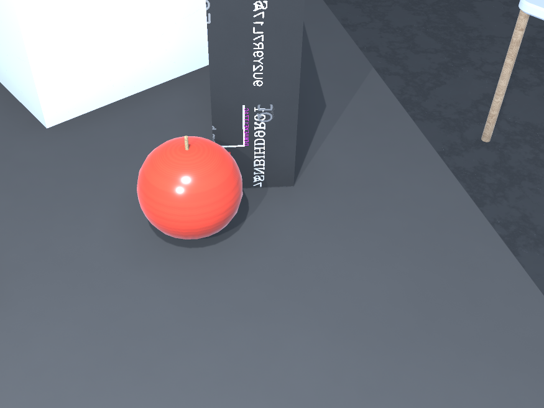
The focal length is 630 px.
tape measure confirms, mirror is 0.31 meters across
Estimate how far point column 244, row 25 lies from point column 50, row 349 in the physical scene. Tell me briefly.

Close to 0.239 meters.

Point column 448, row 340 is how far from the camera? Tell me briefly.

Point column 448, row 340 sits about 0.398 meters away.

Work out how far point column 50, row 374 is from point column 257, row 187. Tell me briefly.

About 0.213 meters apart.

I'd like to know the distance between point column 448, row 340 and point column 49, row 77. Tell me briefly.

~0.383 meters

